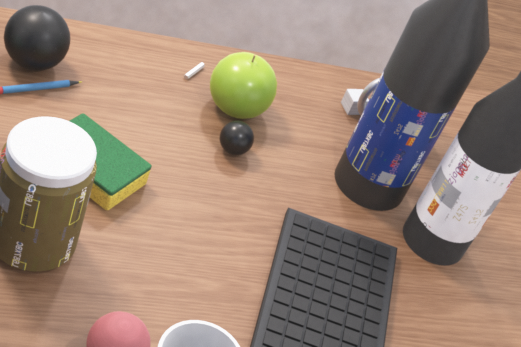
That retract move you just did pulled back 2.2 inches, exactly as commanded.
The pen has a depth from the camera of 44.2 inches.
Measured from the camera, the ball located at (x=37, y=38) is 43.4 inches away.
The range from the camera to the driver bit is 48.5 inches.
